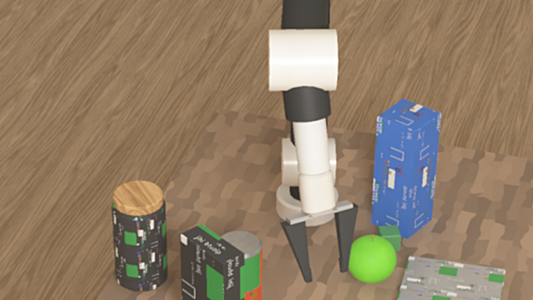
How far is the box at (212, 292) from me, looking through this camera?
2.16 m

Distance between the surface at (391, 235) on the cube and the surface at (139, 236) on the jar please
0.4 m

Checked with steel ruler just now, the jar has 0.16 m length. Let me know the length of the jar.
0.16 m

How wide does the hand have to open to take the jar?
0.07 m

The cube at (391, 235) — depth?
2.34 m

